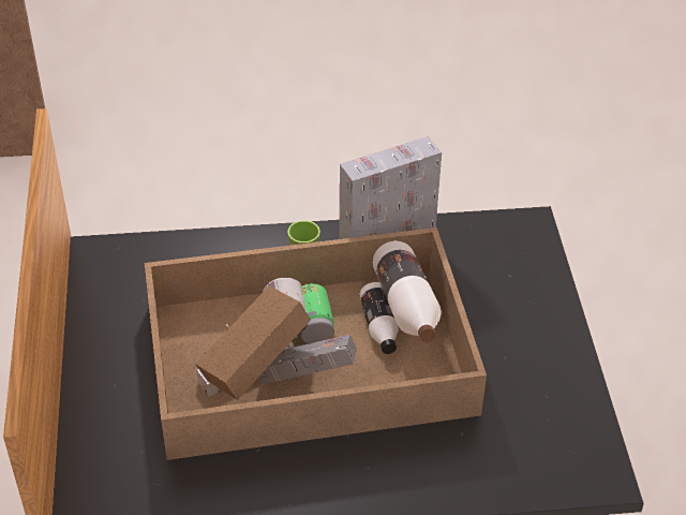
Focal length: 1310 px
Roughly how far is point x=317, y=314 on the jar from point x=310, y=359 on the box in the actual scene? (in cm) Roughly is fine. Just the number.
14
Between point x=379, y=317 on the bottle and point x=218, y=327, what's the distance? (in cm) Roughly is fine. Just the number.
33
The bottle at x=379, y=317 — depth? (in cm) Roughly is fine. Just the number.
260
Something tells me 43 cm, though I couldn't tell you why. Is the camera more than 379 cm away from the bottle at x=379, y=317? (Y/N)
N.
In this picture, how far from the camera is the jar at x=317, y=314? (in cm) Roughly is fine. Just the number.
258
